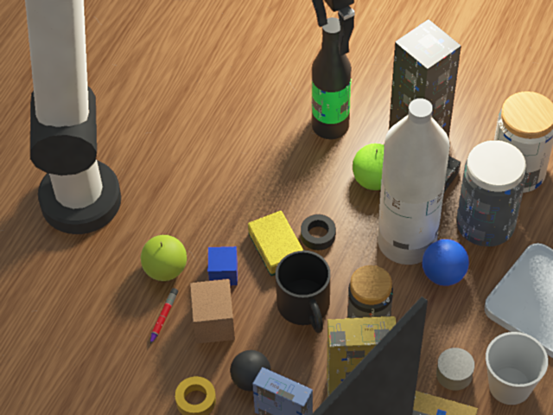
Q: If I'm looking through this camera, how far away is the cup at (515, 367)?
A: 6.2 feet.
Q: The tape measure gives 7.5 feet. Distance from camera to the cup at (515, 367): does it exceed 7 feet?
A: Yes.
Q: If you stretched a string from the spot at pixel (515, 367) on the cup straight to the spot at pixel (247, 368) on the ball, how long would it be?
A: 1.5 feet.
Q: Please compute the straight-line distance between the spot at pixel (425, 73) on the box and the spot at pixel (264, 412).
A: 2.1 feet.
